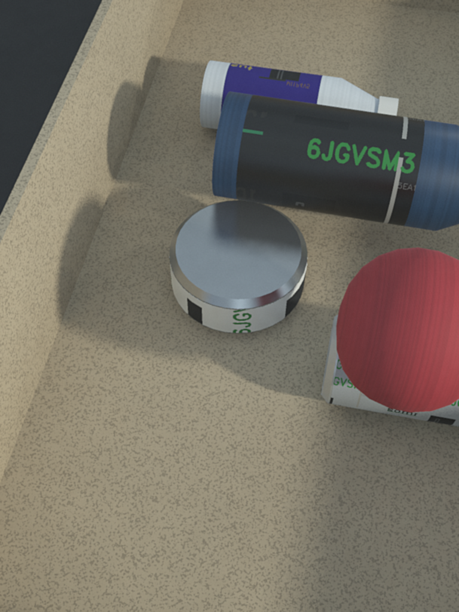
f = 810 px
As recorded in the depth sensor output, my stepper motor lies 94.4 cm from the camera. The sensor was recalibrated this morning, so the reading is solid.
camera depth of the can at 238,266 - 48.6 cm
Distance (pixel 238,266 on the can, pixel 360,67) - 24.9 cm
